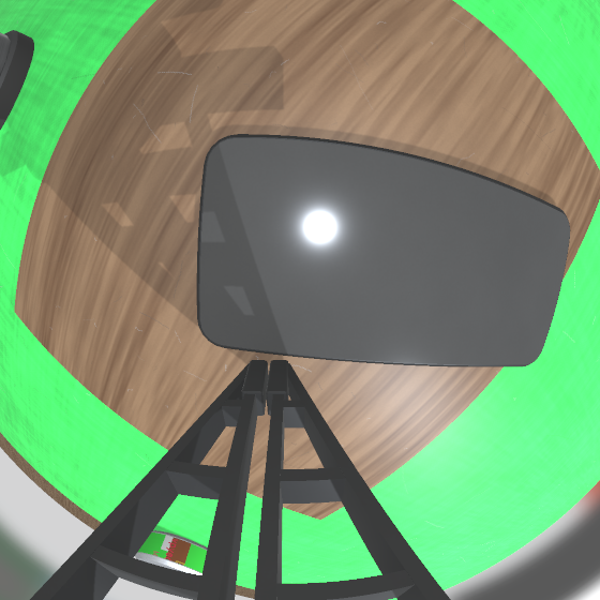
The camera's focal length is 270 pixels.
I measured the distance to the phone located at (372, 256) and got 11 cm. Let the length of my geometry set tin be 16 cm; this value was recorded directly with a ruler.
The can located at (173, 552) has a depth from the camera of 18.3 cm.
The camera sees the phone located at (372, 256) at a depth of 11 cm.
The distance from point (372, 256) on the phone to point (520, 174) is 10.3 cm.
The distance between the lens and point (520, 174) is 10.4 cm.
